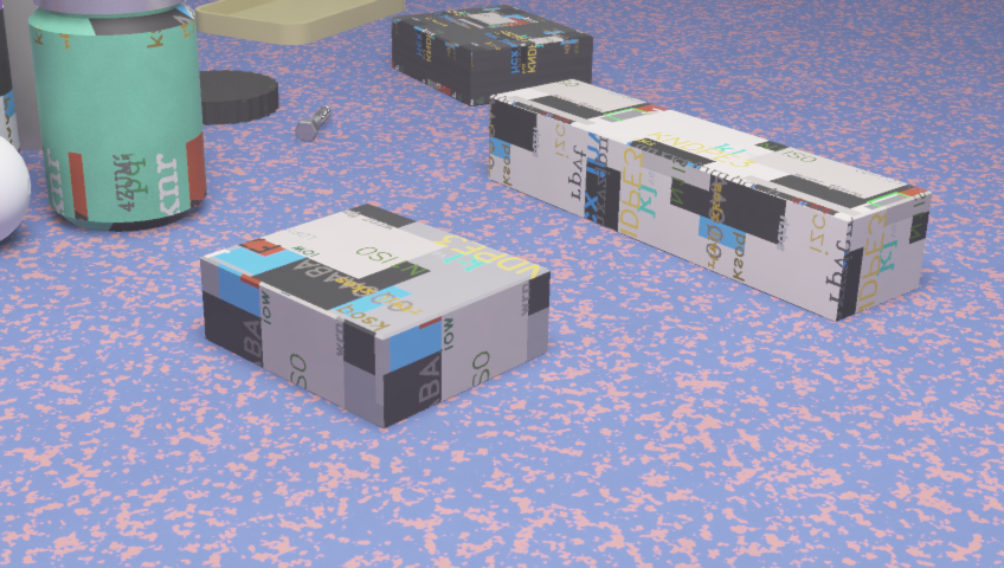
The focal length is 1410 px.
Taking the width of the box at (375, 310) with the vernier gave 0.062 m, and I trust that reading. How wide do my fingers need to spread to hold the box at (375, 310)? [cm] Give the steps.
Real size: about 6.2 cm, as given
Answer: 6.2 cm
